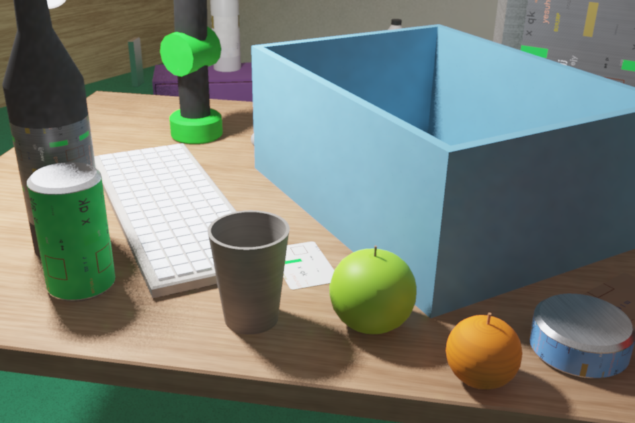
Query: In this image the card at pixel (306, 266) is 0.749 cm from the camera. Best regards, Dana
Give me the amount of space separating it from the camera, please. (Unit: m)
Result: It looks closer to 0.749m, so I'd double-check that 0.749 cm.
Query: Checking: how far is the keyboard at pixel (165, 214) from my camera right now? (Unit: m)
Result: 0.816m
